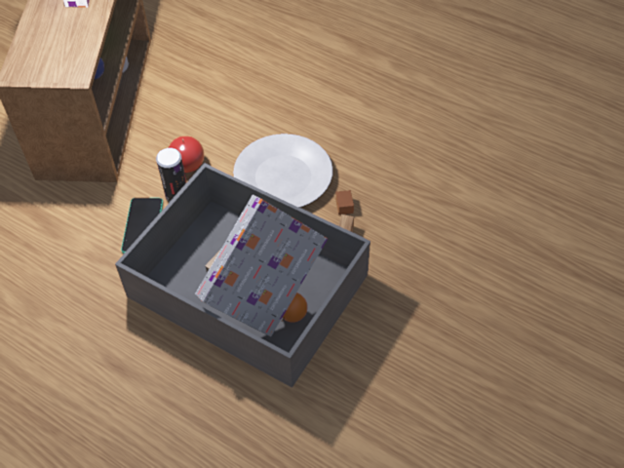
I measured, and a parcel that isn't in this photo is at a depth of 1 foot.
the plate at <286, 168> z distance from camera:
6 feet
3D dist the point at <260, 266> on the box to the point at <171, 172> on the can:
1 foot
